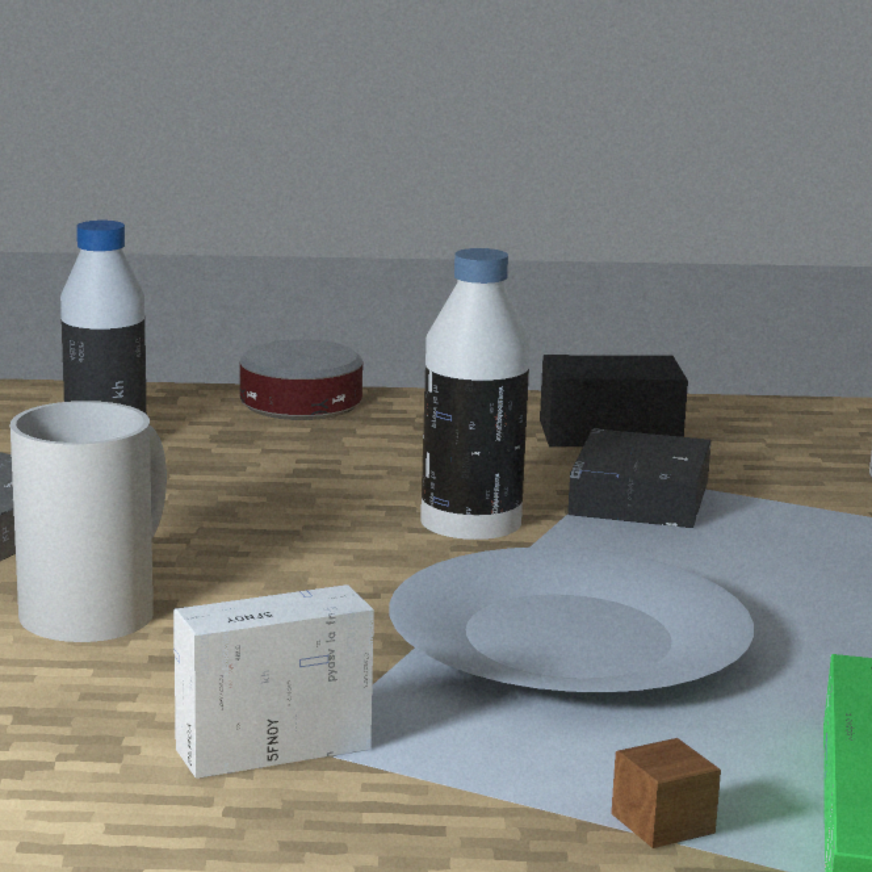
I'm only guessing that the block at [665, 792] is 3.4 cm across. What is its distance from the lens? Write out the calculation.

True size ≈ 4.3 cm
Edge pixels: (614, 789), (717, 796)
Apparent size = √((717 − 614)² + (796 − 789)²) = 103 px
Focal length ≈ 2040 px
Distance from the camera = focal length × true size / apparent size = 2040 × 4.3 / 103 = 85.2 cm
